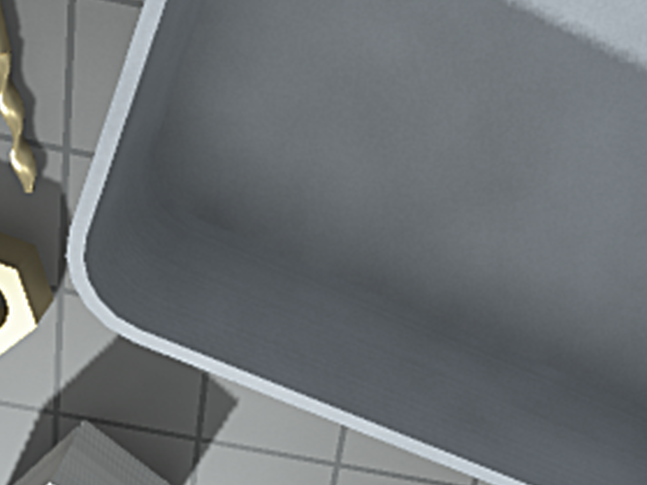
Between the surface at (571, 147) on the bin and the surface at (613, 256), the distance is 0.029 meters.
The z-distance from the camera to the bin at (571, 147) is 0.263 meters.
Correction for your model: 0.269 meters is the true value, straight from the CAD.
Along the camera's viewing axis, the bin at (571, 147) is 0.269 meters out.
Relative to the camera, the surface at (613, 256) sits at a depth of 0.279 meters.
